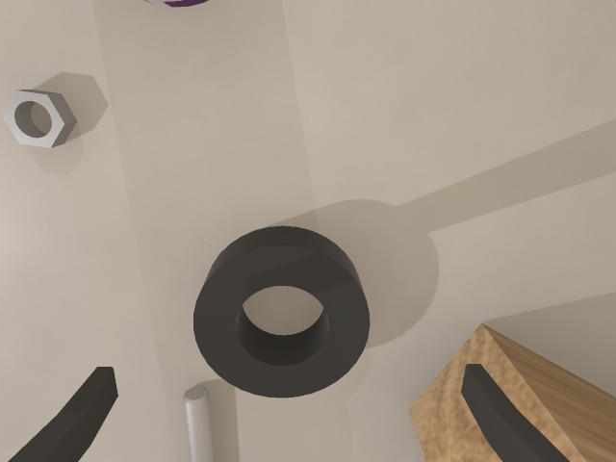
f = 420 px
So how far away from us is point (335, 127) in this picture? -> The depth is 14.2 cm.
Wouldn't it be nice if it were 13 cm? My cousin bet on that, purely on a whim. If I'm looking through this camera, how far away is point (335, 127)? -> About 14.2 cm.
